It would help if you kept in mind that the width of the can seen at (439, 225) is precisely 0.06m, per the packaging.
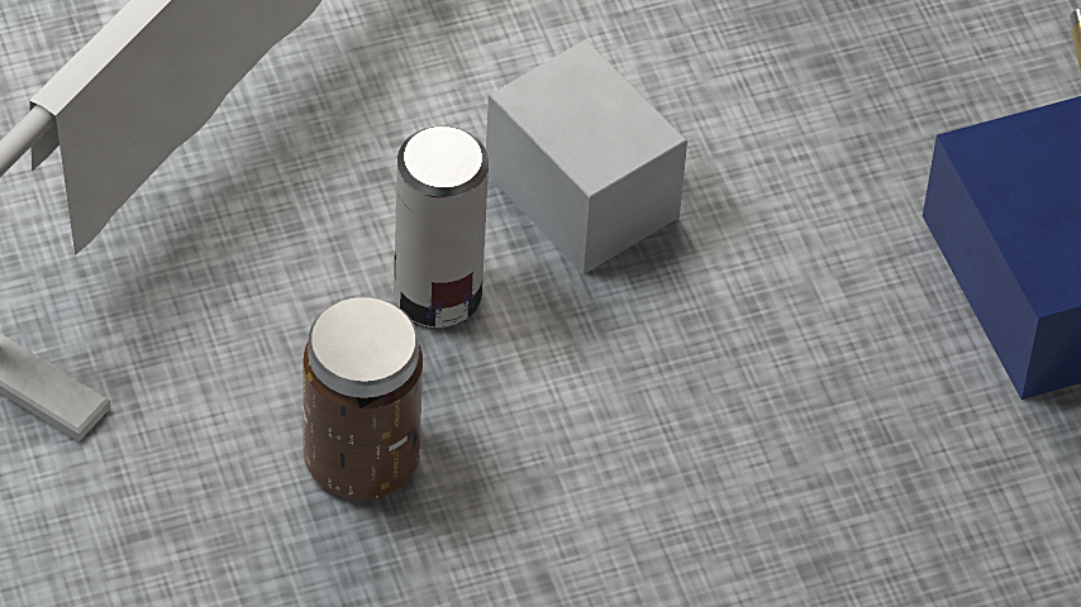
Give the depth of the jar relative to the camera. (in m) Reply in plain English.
The camera is 2.87m from the jar.
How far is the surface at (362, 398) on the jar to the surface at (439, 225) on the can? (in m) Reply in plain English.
It comes to 0.15m.
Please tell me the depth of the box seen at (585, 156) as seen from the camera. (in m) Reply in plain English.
3.04m from the camera.
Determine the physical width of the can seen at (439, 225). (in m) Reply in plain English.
The answer is 0.06m.
